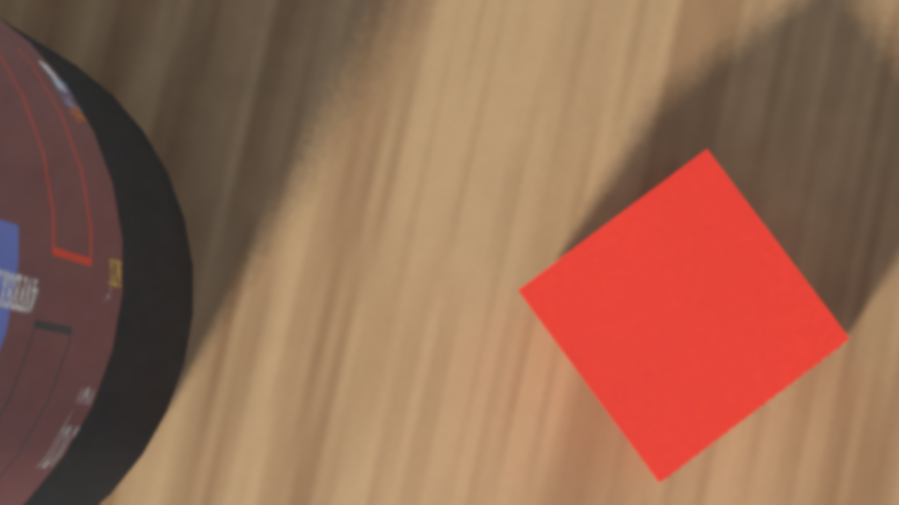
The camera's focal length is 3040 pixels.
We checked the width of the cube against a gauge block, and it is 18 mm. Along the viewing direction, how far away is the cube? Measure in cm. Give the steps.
Physical size ≈ 1.8 cm (as stated)
Edge pixels: (590, 385), (778, 244)
Apparent size = √((778 - 590)² + (385 - 244)²) = 235 px
Depth = focal length × physical size / apparent size = 3040 × 1.8 / 235 = 23.3 cm
